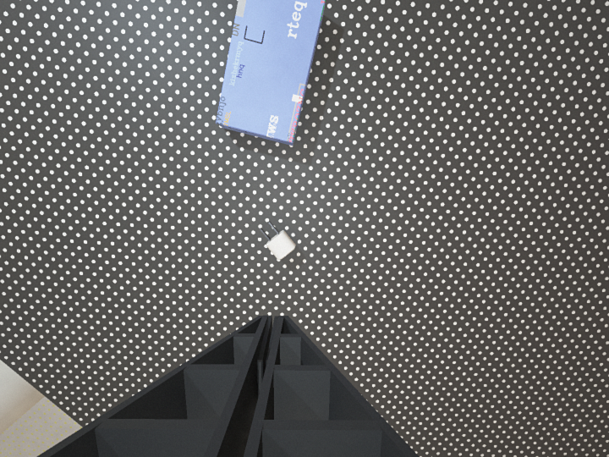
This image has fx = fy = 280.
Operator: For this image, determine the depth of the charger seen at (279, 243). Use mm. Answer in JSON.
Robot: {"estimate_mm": 317}
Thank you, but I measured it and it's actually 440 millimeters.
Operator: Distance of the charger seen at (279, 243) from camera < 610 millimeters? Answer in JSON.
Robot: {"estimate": true}
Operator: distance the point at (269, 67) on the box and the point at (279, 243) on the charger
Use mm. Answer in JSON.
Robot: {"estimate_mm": 249}
